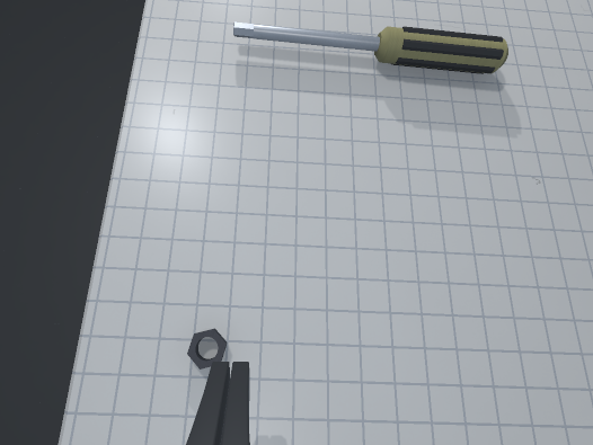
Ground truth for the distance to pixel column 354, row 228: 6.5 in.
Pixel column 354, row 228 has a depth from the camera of 6.5 in.
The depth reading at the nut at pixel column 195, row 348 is 5.3 in.
